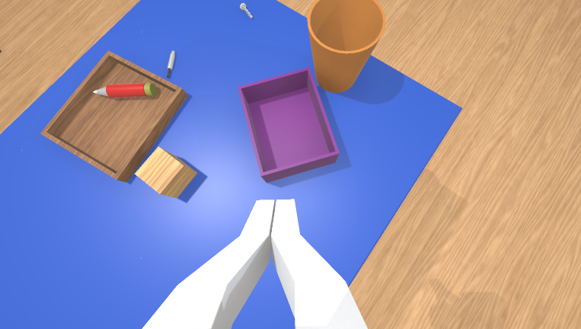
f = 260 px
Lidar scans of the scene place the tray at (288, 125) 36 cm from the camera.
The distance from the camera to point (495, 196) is 111 cm.
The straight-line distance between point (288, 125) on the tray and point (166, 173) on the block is 16.3 cm.
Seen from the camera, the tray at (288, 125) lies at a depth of 36 cm.
